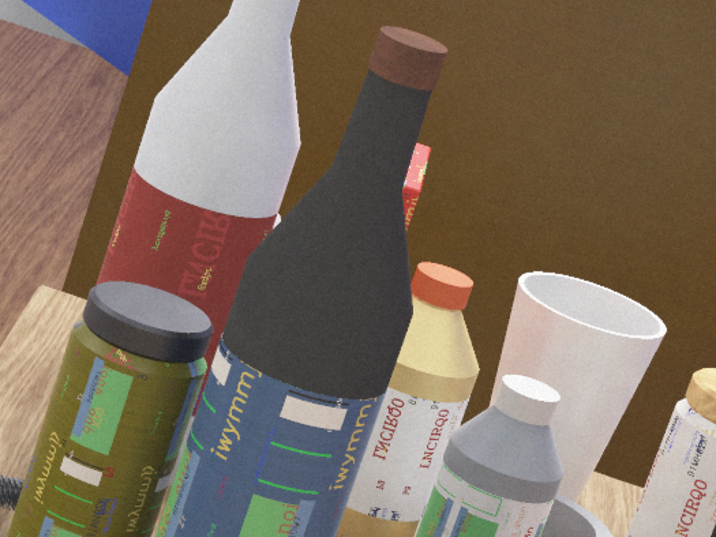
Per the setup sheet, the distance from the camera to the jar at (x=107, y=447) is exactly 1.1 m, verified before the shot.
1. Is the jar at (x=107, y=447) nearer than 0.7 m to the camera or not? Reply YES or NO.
NO
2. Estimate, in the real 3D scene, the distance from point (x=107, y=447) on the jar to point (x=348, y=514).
0.2 m
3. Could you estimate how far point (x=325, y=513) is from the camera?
1.1 m
